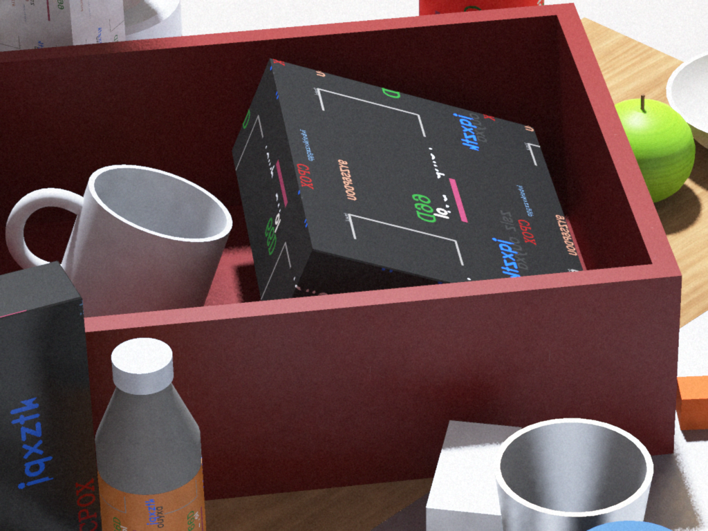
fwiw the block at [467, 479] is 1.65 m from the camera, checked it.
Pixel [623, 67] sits 2.09 m from the camera.
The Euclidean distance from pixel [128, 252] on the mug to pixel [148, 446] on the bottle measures 0.19 m.
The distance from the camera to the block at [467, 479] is 1.65 m.
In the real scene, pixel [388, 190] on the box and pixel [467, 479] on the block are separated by 0.2 m, point to point.
